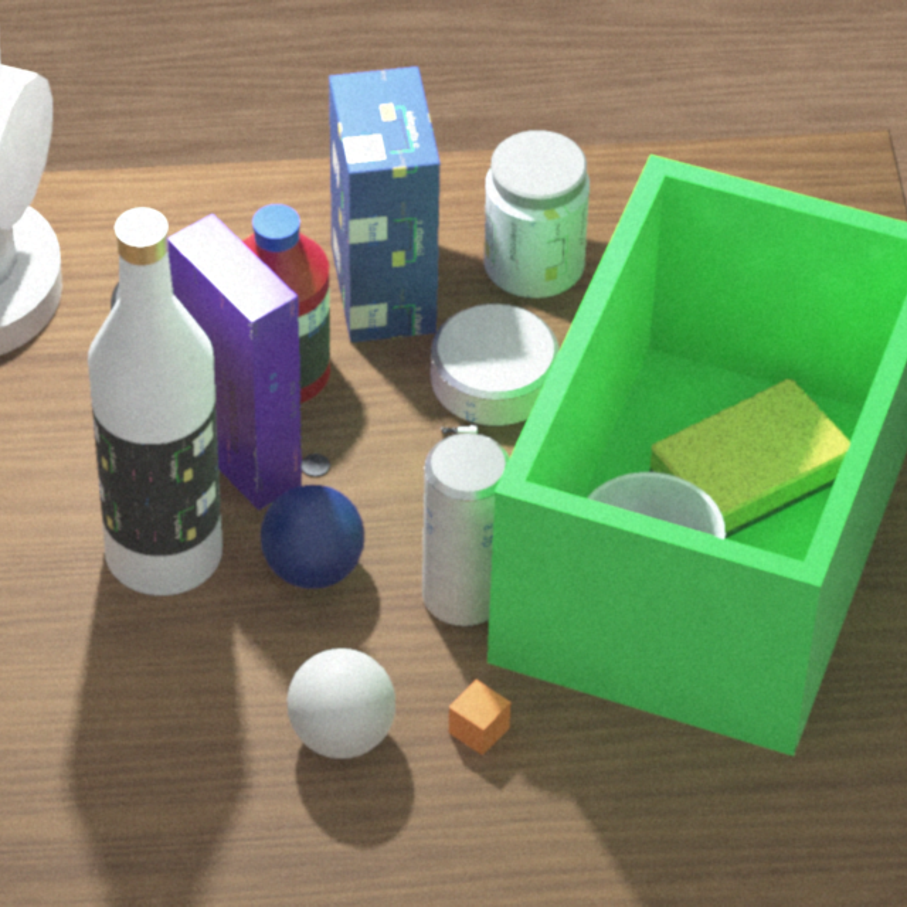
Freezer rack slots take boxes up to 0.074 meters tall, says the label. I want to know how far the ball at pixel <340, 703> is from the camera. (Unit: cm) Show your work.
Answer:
Physical size ≈ 6.5 cm
Endpoints: (288, 703), (394, 703)
Apparent size = 394 − 288 = 106 px
Focal length ≈ 3570 px
Distance = focal length × physical size / apparent size = 3570 × 6.5 / 106 = 218.9 cm
